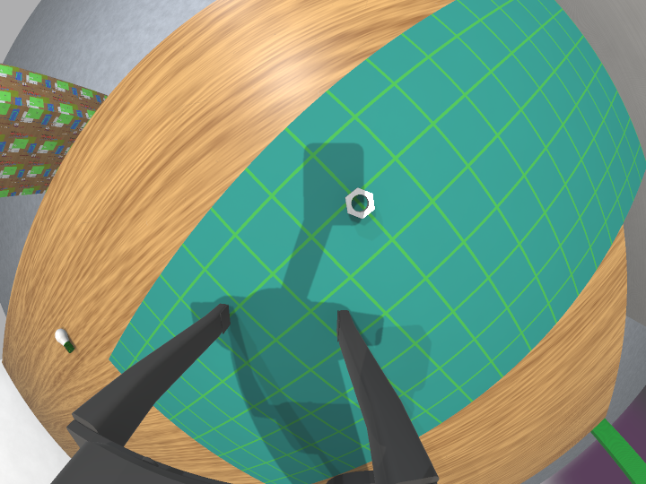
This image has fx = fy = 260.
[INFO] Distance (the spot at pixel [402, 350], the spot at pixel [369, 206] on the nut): 108 mm
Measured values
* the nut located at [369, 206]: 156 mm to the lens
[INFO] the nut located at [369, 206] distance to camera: 156 mm
